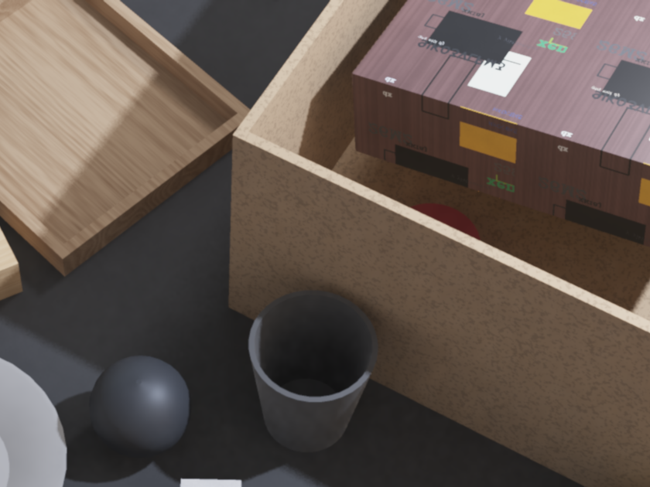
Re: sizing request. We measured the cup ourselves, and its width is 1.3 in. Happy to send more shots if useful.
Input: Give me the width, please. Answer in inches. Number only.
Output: 1.3
